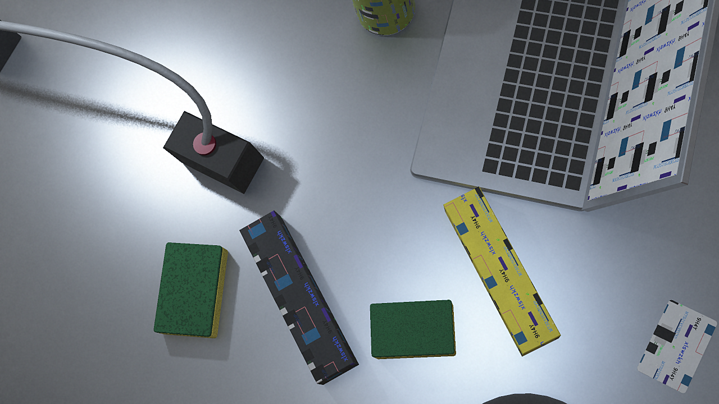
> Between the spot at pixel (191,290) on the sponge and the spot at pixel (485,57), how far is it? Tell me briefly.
About 44.4 centimeters apart.
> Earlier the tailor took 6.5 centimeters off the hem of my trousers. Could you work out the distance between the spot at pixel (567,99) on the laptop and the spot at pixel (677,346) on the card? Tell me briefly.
It's about 30.1 centimeters.
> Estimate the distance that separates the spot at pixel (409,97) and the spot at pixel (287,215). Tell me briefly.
I'd say 20.5 centimeters.
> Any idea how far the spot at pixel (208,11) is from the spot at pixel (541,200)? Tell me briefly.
Approximately 49.4 centimeters.
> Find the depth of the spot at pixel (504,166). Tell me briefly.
Its depth is about 97.2 centimeters.
